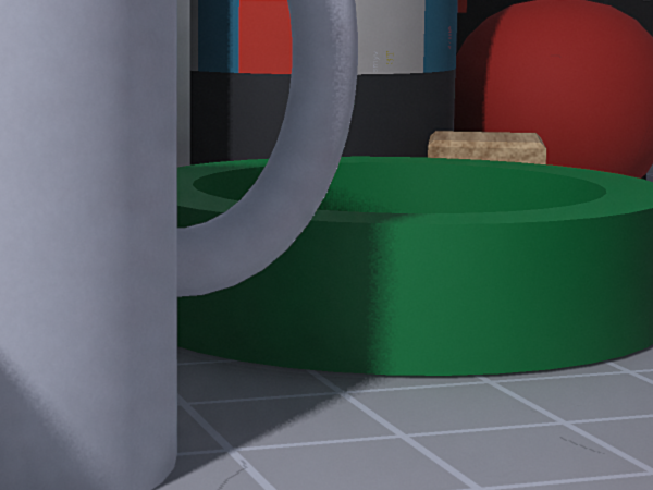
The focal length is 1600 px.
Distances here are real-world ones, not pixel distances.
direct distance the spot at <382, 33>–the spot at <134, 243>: 8 inches.
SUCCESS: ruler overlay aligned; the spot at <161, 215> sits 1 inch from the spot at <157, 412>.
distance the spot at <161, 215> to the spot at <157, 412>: 1 inch.
